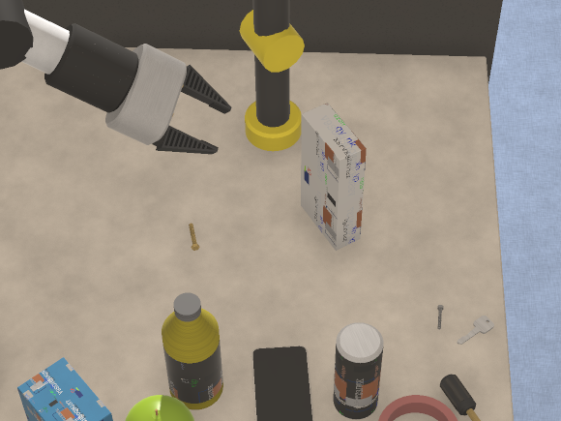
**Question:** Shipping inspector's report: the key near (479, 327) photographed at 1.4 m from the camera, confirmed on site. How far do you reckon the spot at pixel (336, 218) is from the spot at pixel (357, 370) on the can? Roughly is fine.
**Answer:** Between the spot at pixel (357, 370) on the can and the spot at pixel (336, 218), the distance is 0.2 m.

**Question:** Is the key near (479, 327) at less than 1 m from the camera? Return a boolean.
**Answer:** False

